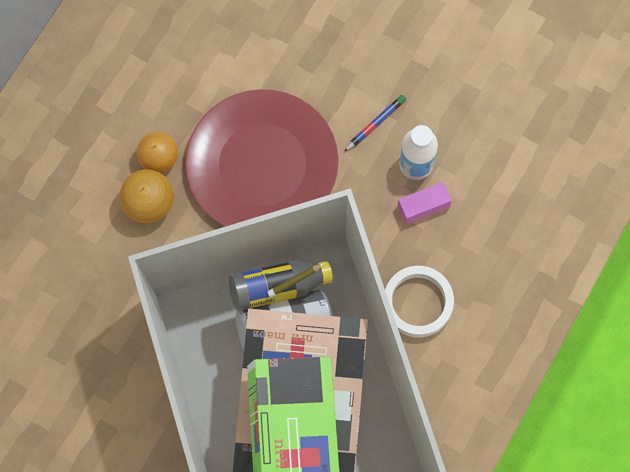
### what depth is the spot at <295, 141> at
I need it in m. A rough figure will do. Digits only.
2

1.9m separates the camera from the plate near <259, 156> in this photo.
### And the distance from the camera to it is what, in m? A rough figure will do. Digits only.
1.9

